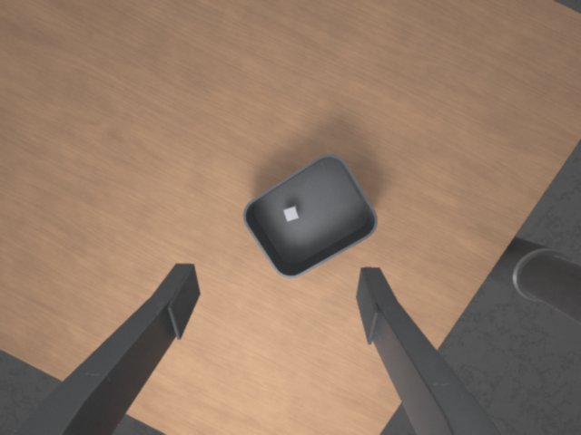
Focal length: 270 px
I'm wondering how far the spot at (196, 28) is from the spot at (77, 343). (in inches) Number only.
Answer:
25.5
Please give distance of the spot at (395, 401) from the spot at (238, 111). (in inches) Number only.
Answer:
23.8
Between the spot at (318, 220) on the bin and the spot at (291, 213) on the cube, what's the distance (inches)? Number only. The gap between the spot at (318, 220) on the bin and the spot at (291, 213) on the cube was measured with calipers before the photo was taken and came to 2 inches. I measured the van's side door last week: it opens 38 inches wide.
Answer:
2
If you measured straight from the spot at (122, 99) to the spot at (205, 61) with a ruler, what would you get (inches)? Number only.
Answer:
6.4
